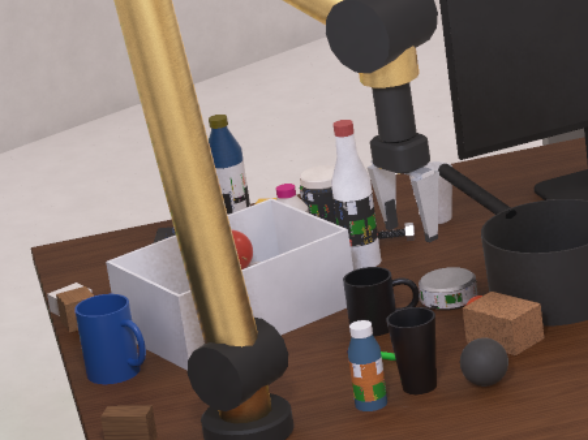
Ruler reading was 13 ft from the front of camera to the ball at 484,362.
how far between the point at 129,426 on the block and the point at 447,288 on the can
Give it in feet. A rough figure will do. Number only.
2
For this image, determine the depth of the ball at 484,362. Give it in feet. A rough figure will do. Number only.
13
